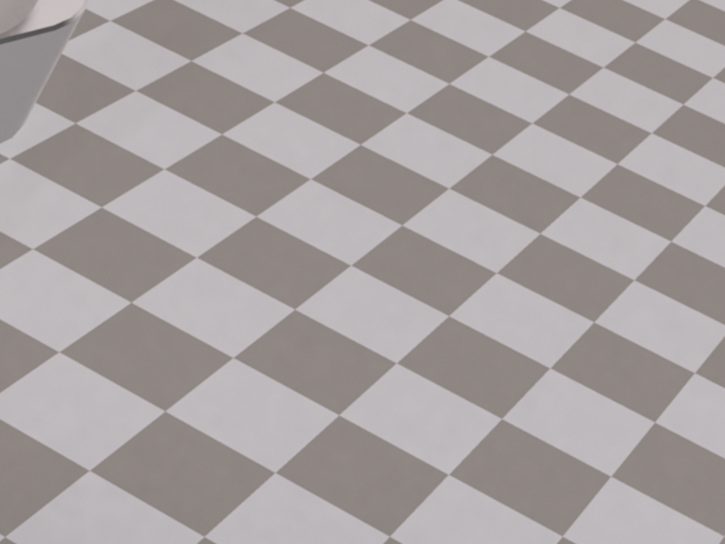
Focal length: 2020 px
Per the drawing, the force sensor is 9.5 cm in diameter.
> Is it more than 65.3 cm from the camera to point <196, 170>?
yes
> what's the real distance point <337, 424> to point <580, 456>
about 10 cm
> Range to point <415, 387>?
about 81.5 cm
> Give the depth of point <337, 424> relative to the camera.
about 78.1 cm
